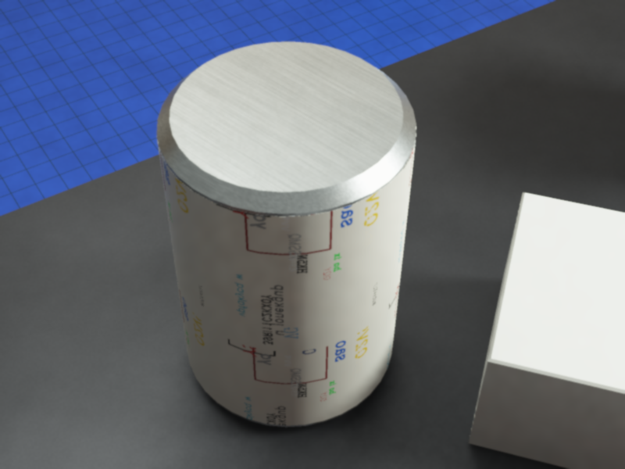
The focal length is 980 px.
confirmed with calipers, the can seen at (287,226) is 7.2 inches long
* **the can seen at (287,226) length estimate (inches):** 7.2
